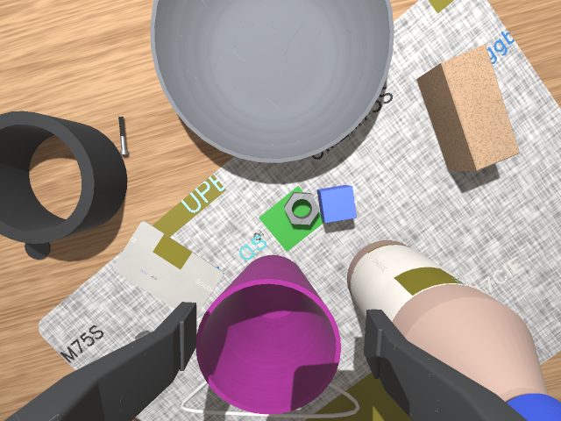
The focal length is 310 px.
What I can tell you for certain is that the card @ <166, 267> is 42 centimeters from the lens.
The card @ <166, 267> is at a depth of 42 centimeters.
